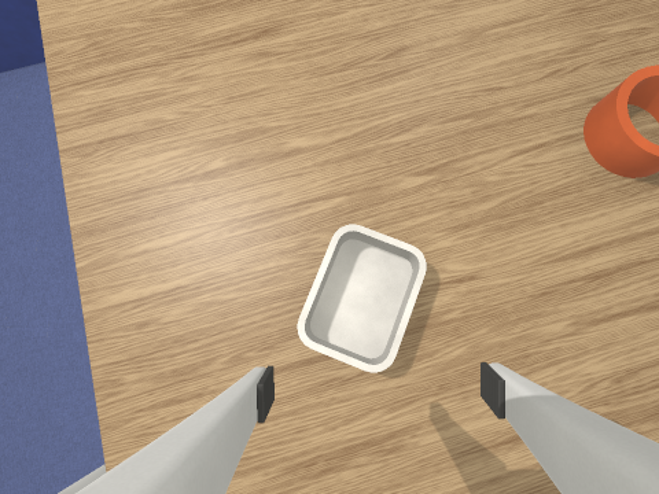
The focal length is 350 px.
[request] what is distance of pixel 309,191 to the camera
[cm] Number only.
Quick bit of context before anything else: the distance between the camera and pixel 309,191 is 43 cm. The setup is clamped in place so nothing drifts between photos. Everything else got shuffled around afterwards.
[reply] 43
